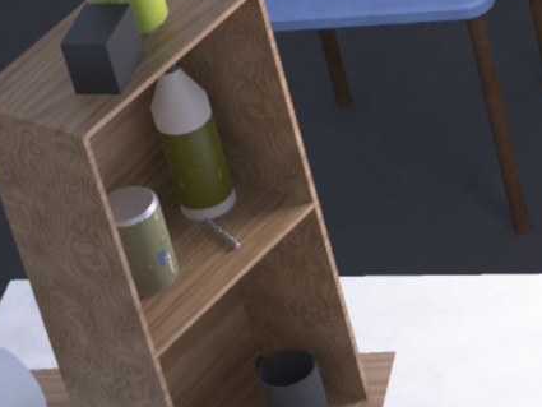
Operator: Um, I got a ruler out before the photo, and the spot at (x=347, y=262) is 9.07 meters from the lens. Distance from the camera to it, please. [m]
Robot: 9.07 meters.
